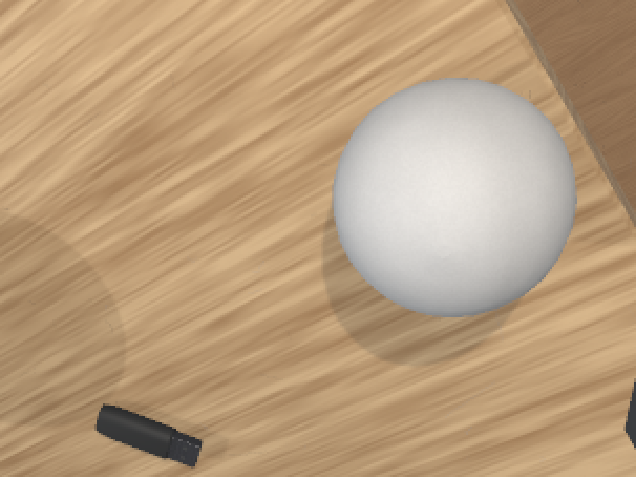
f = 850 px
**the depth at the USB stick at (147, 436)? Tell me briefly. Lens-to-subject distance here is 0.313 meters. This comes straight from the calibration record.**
It's 0.313 meters, as stated.

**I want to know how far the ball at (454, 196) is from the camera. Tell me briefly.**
Depth: 0.194 meters.

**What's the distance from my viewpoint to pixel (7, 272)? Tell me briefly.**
It's 0.303 meters away.

